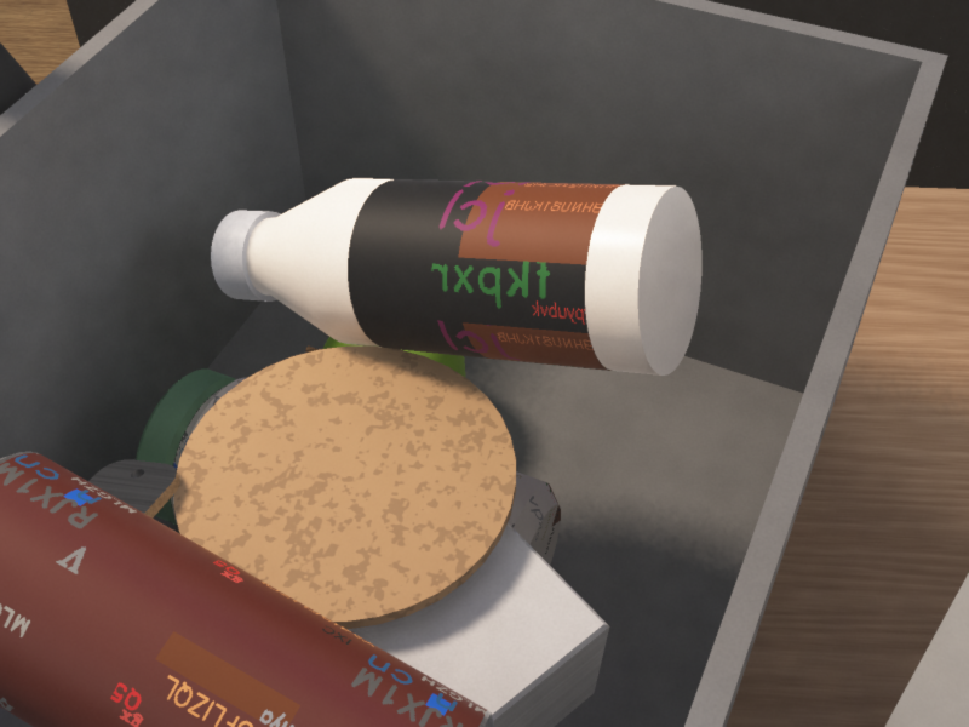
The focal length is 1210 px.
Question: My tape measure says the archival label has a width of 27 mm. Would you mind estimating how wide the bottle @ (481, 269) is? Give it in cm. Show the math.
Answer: Distance ≈ 35.7 cm
Endpoints: (448, 354), (464, 180)
Size in the image = √((464 - 448)² + (354 - 180)²) = 175 px
Physical size = distance · size in the image / focal length = 35.7 · 175 / 1210 = 5.2 cm
